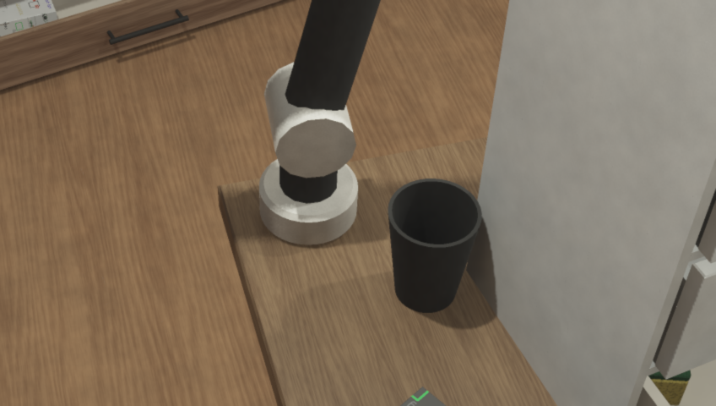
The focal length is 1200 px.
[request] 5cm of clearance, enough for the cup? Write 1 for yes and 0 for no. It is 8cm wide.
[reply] 0
